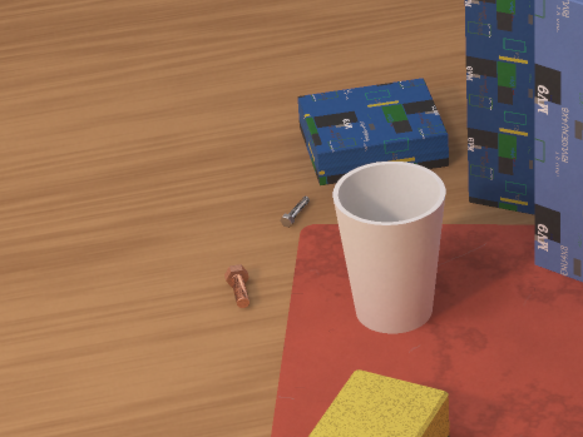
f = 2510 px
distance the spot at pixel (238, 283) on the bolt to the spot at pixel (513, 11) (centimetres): 23
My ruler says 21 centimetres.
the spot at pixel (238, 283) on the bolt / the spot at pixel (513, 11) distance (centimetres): 21
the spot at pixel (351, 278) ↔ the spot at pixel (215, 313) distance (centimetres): 8
